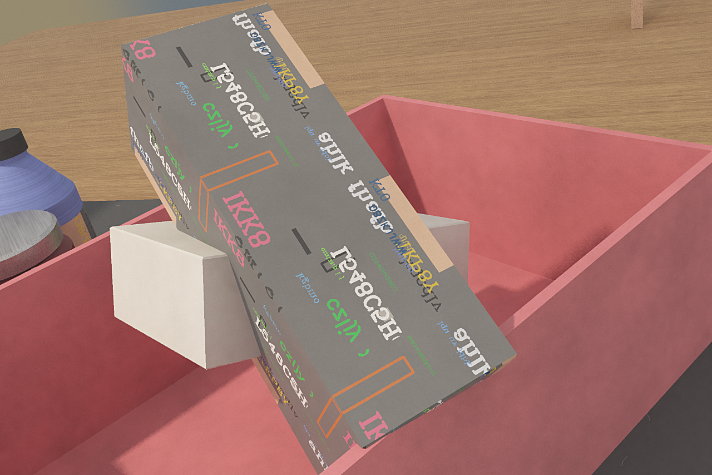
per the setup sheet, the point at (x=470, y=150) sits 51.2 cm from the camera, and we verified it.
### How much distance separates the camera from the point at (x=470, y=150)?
51.2 cm

